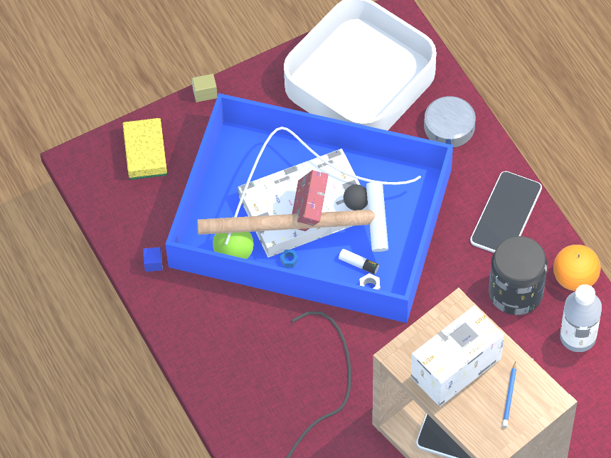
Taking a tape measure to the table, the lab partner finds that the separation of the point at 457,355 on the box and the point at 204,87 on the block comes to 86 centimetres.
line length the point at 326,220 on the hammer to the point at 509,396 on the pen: 54 centimetres
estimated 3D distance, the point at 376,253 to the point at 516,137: 101 centimetres
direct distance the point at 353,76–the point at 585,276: 60 centimetres
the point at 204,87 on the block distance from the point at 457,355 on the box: 86 centimetres
